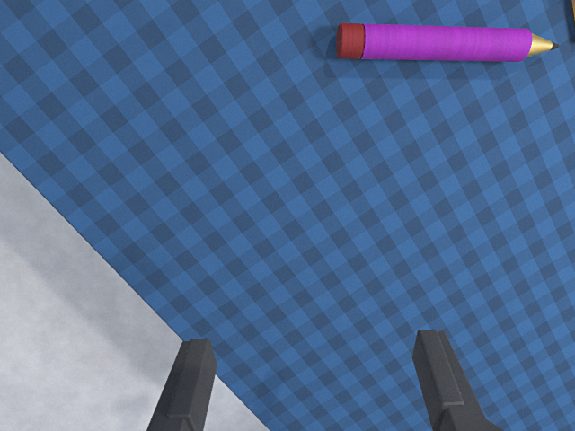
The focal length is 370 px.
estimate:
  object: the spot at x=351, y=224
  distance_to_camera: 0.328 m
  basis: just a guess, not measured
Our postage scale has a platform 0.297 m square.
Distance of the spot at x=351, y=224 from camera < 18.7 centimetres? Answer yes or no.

no

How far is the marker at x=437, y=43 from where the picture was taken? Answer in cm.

roughly 19.6 centimetres

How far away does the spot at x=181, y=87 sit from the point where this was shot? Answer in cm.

roughly 21.7 centimetres

